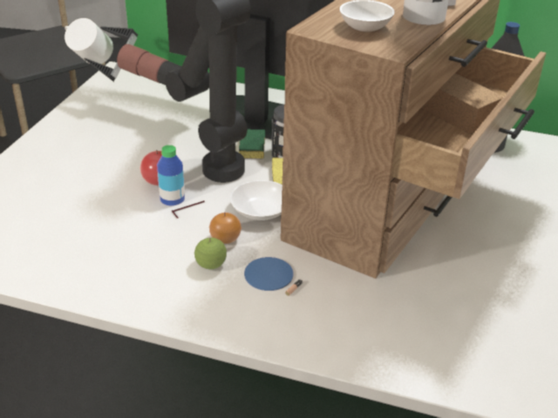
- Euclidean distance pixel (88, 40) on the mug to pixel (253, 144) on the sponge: 49 cm
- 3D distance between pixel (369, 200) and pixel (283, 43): 59 cm
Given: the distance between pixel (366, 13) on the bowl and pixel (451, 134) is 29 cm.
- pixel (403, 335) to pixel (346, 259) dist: 20 cm
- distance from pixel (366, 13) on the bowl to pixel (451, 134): 29 cm
